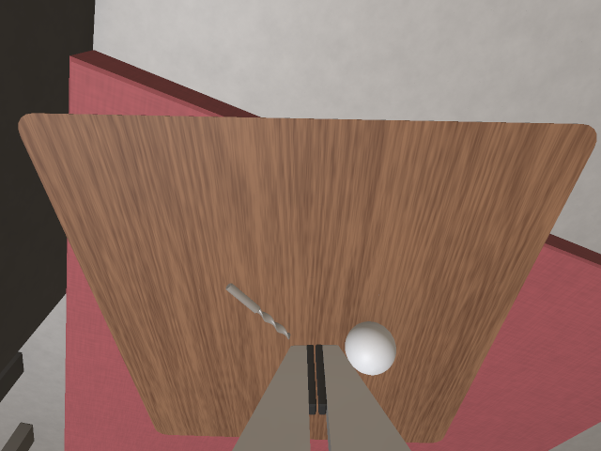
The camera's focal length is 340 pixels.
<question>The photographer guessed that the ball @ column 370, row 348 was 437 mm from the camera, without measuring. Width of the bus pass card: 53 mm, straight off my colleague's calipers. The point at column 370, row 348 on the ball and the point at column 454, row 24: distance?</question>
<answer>836 mm.</answer>
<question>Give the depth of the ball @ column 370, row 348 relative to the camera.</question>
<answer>268 mm.</answer>
